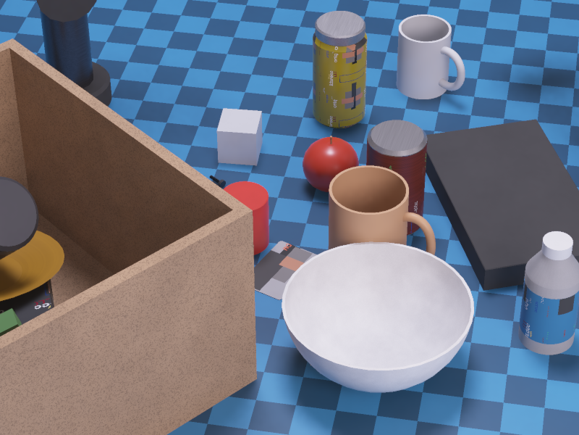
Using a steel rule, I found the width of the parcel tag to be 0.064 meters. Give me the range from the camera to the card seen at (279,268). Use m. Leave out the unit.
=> 1.82
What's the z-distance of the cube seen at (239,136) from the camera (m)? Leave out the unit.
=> 1.94
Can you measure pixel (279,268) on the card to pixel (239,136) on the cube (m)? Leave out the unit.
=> 0.2
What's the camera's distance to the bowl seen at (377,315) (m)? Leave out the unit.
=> 1.74
